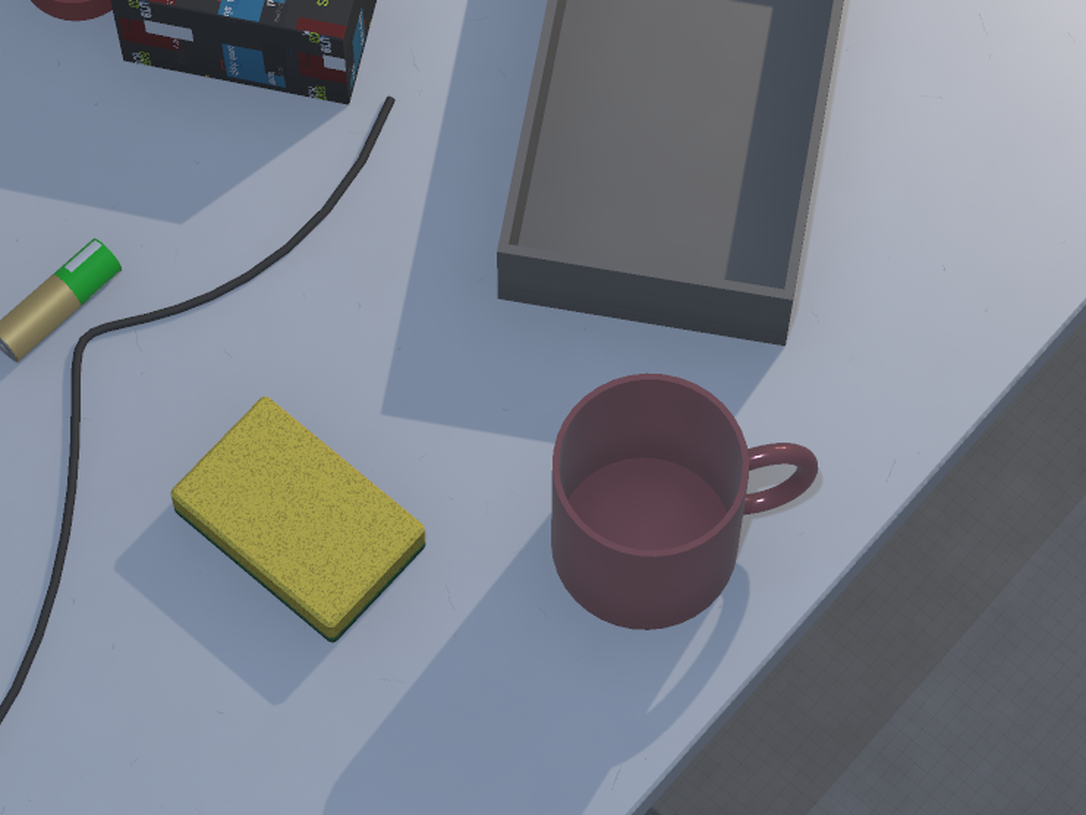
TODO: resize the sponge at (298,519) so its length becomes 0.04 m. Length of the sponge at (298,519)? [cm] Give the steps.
Depth ≈ 178.3 cm
Edge pixels: (214, 447), (384, 590)
Size in the image = √((384 - 214)² + (590 - 447)²) = 222 px
Focal length ≈ 3740 px
Actual size = depth · size in the image / focal length = 178.3 · 222 / 3740 = 10.6 cm
